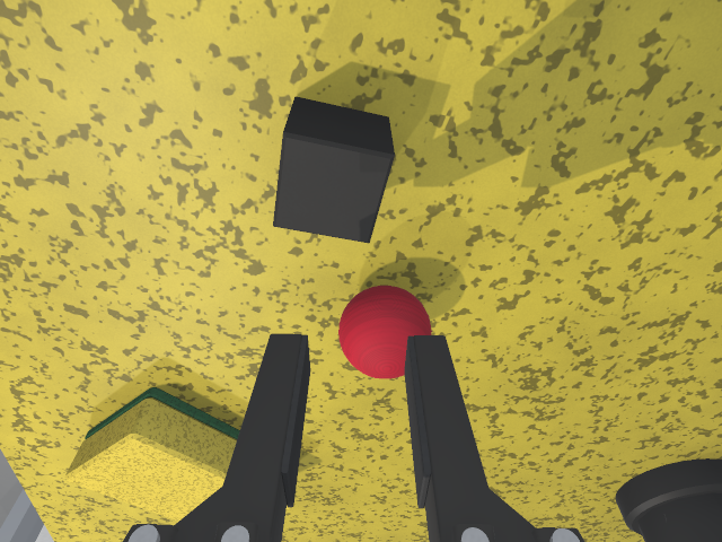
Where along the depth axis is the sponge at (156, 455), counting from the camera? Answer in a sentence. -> The camera sees the sponge at (156, 455) at a depth of 232 mm.
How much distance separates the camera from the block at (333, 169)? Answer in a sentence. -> The distance from the camera to the block at (333, 169) is 126 mm.
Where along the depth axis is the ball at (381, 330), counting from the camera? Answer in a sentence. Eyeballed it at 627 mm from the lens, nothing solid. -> The camera sees the ball at (381, 330) at a depth of 168 mm.
